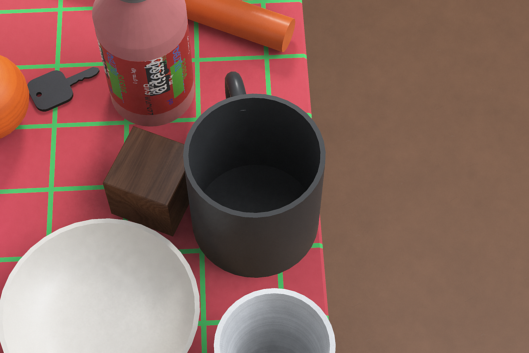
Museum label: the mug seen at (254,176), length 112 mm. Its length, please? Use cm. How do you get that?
Actual size = 11.2 cm (from the question)
There's nothing to calculate: the length is 11.2 cm.
